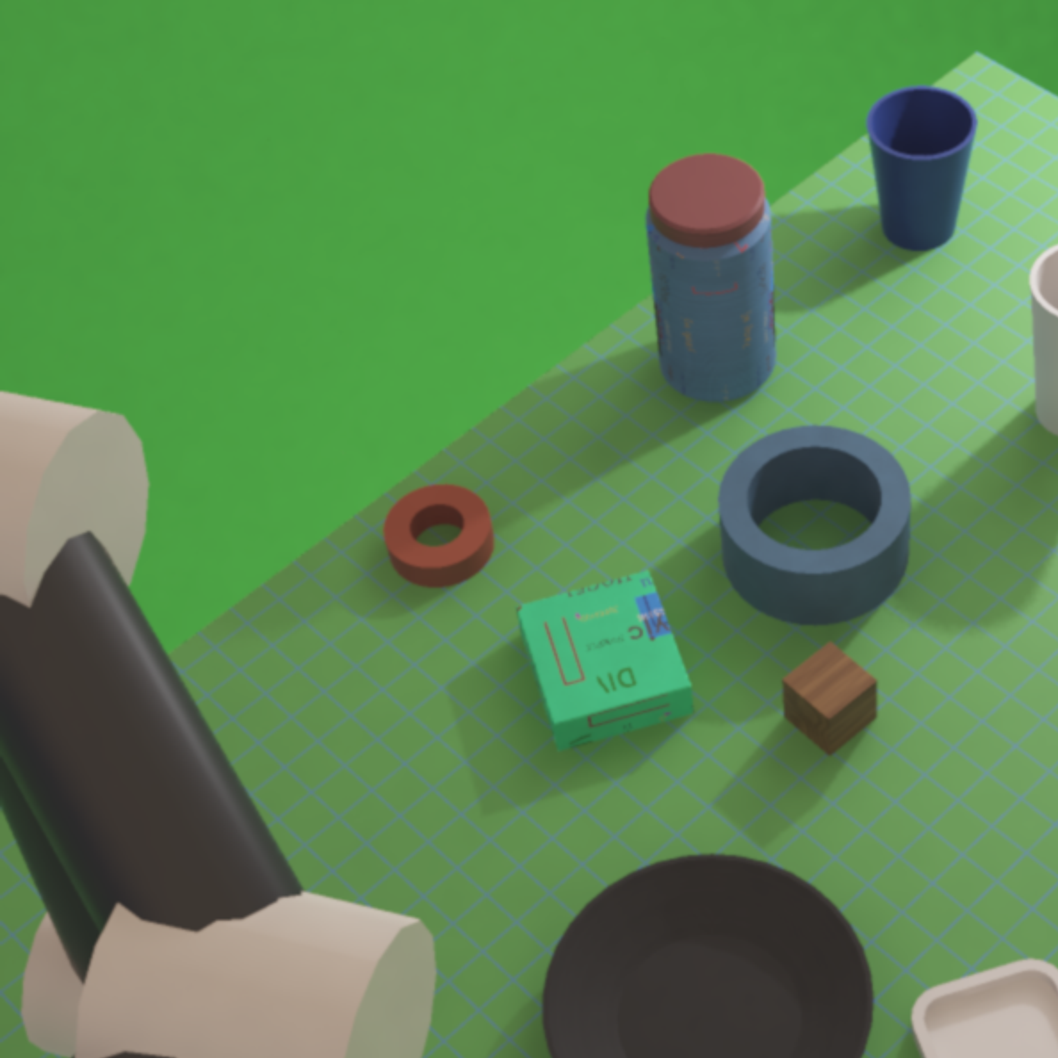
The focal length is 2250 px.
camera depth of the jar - 1.29m
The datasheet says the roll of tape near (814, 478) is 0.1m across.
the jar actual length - 0.15m
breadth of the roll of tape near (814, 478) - 0.1m
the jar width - 0.07m
